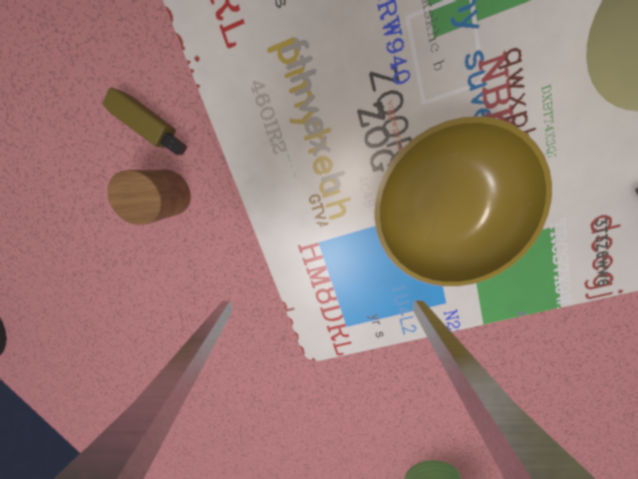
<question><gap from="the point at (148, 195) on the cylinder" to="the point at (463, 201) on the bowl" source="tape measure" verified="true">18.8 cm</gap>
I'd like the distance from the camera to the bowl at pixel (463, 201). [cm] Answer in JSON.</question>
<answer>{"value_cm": 15.8}</answer>
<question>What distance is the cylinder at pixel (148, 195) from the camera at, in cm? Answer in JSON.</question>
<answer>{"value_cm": 14.2}</answer>
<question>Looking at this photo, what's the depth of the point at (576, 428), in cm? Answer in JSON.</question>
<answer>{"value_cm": 20.7}</answer>
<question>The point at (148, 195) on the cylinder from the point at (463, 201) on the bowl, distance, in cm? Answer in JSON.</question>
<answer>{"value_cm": 18.8}</answer>
